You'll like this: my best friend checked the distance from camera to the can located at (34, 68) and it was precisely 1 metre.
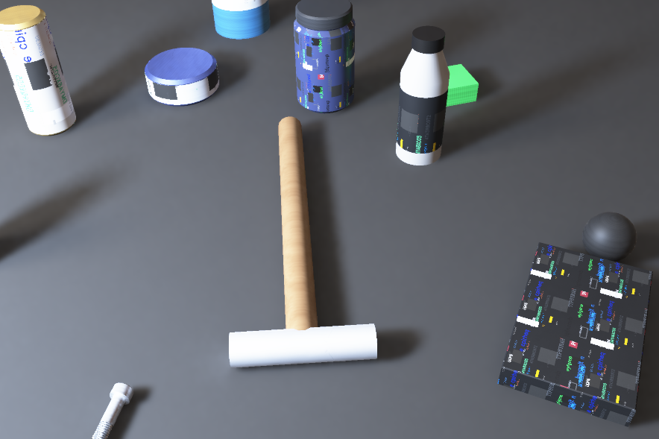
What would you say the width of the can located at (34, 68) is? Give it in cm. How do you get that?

Depth ≈ 100.0 cm (given)
Edges: (11, 78), (58, 62)
Size in pixels = √((58 − 11)² + (78 − 62)²) = 50 px
Focal length ≈ 700 px
Actual size = depth × size in pixels ÷ focal length = 100.0 × 50 ÷ 700 = 7.1 cm
